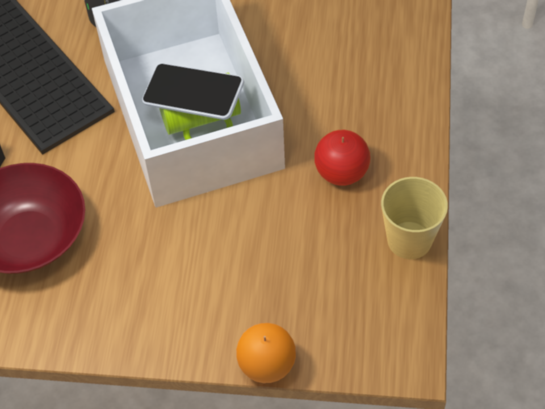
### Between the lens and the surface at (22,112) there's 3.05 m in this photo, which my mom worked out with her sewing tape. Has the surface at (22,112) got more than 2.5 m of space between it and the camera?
Yes.

